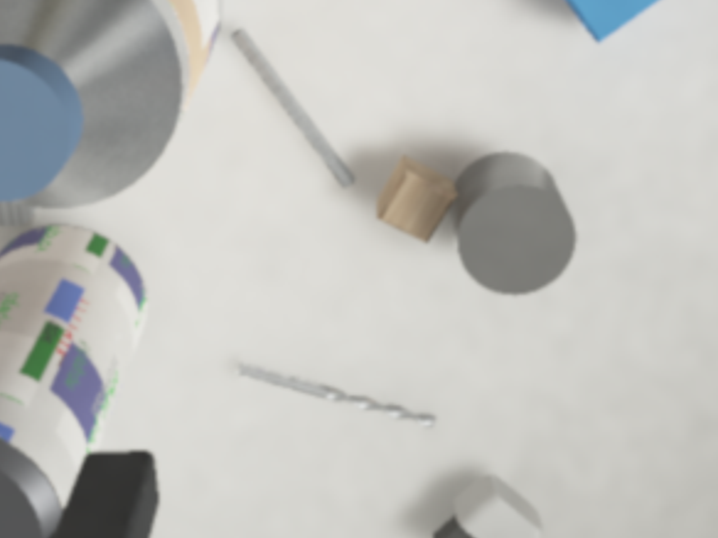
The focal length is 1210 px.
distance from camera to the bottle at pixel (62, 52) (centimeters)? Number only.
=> 25.7
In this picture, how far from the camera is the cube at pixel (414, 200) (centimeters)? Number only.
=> 37.7
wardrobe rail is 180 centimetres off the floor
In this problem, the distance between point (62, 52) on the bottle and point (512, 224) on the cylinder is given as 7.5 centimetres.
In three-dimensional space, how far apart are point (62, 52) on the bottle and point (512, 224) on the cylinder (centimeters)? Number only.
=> 7.5
